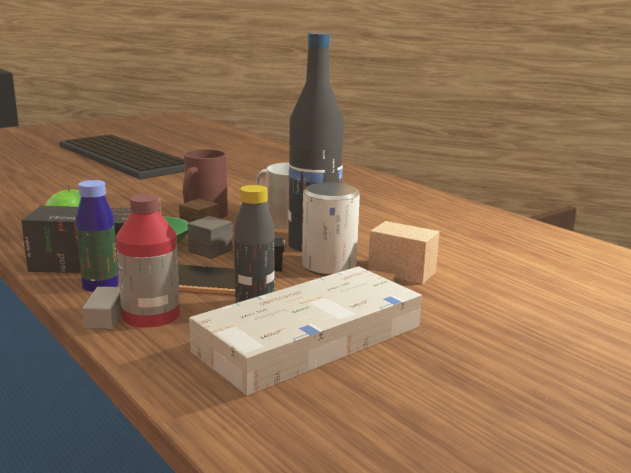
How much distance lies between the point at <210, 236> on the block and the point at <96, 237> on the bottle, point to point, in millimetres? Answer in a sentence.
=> I'd say 170 mm.
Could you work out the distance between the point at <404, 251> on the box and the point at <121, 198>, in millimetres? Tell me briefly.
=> 569 mm
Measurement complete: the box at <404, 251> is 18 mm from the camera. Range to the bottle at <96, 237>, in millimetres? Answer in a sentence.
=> It's roughly 844 mm from the lens.
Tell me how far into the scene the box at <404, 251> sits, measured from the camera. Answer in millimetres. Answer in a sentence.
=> Roughly 909 mm. The 18 mm figure must have the wrong number or unit.
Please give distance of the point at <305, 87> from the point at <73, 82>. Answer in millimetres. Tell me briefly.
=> 3407 mm
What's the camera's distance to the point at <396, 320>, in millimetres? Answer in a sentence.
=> The point at <396, 320> sits about 765 mm away.
